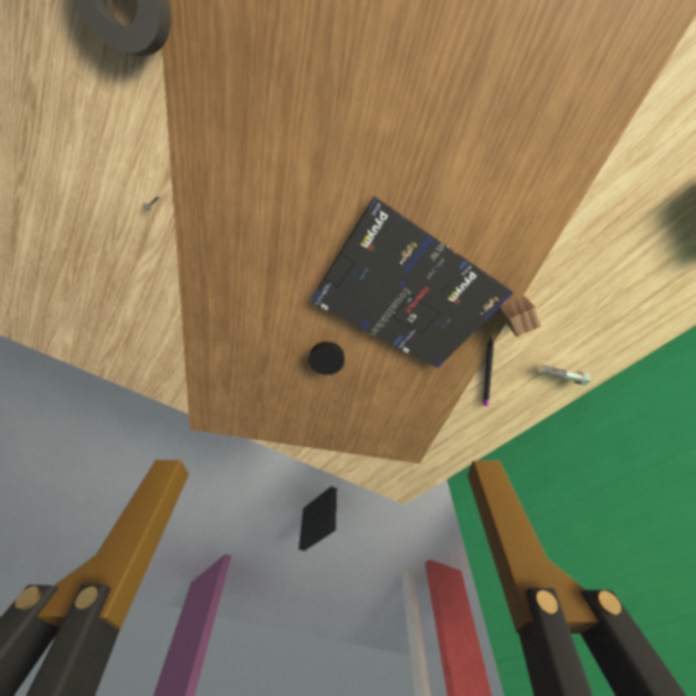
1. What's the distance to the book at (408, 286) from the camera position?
377 millimeters
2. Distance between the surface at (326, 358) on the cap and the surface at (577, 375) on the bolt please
350 millimeters
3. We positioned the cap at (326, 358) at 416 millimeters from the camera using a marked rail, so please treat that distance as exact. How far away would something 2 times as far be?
832 millimeters
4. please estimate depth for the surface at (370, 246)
334 millimeters
